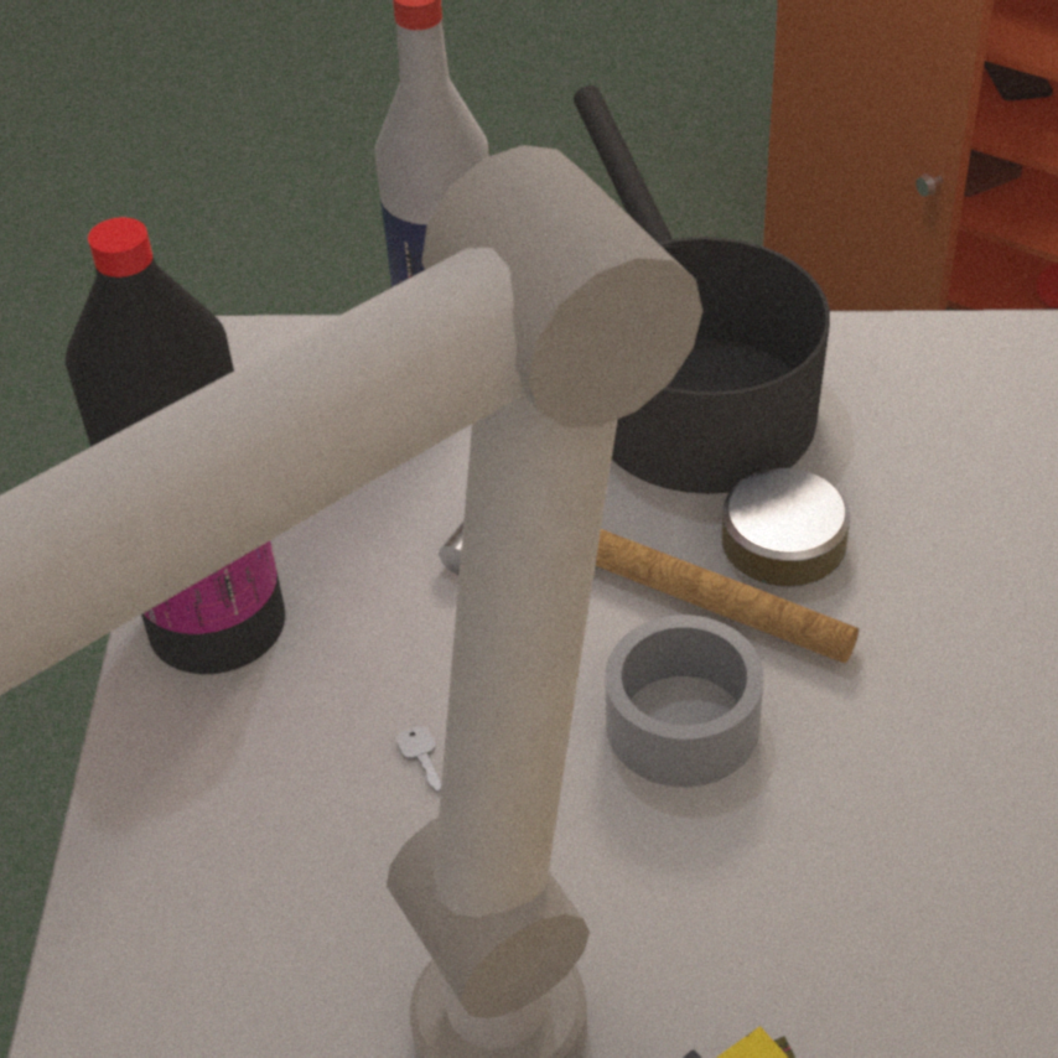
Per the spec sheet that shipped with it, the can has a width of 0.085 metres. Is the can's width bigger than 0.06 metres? yes
